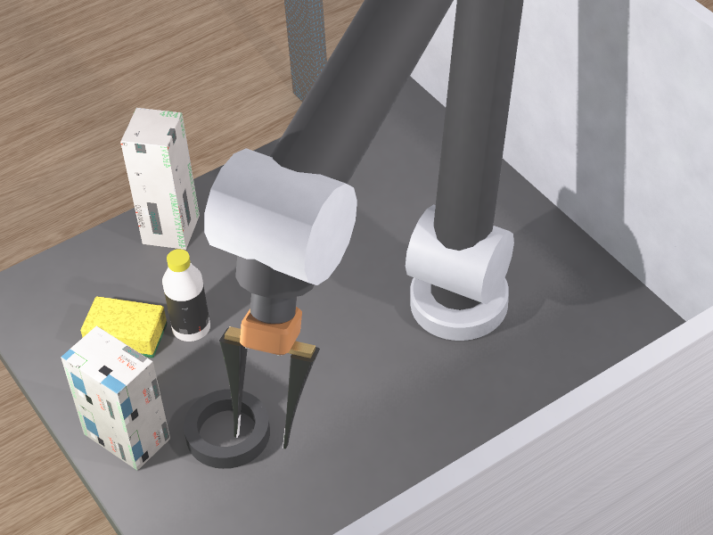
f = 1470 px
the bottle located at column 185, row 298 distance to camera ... 1.97 meters.
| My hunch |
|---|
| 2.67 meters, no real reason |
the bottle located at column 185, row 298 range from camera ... 1.97 meters.
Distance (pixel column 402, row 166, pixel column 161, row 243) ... 0.39 meters.
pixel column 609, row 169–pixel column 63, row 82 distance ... 2.09 meters.
